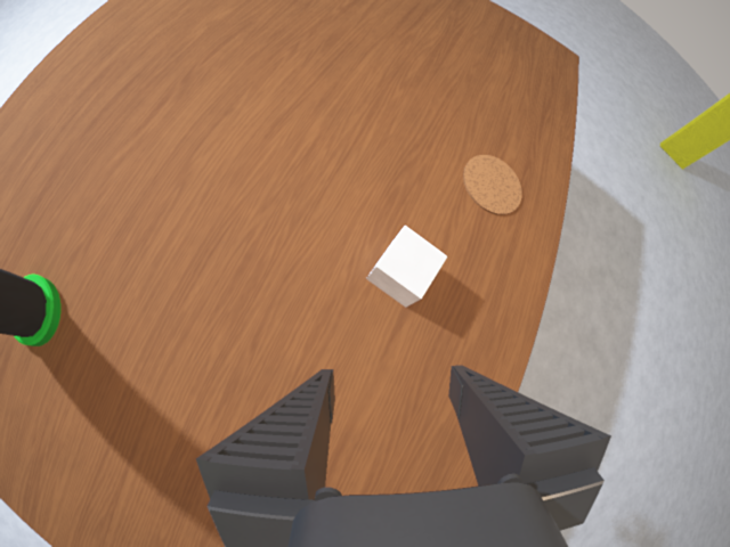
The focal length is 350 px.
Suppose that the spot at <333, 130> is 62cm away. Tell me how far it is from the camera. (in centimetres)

62cm.

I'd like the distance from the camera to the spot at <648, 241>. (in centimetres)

188.1cm.

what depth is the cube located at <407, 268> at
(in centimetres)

49.3cm.

